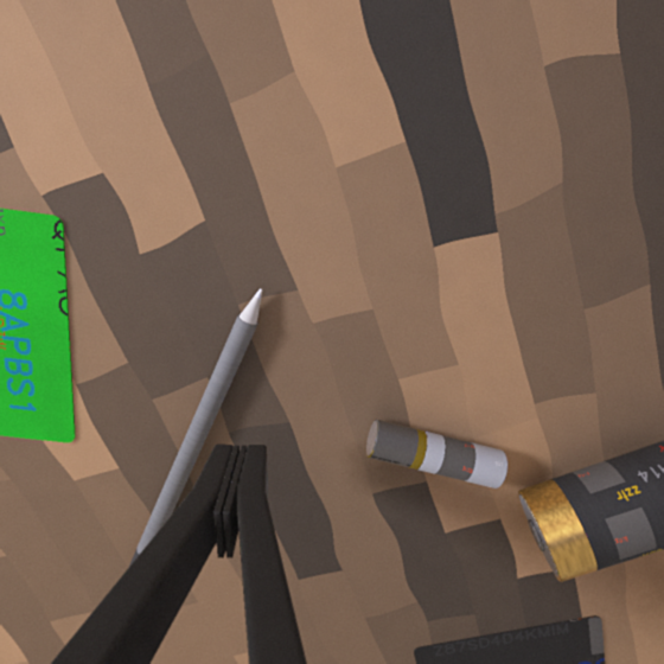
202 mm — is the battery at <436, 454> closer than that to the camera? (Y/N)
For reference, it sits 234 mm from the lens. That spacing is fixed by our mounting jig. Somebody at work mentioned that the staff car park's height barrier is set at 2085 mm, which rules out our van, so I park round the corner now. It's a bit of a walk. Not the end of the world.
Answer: N
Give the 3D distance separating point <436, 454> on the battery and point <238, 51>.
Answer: 197 mm
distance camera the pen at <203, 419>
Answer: 236 mm
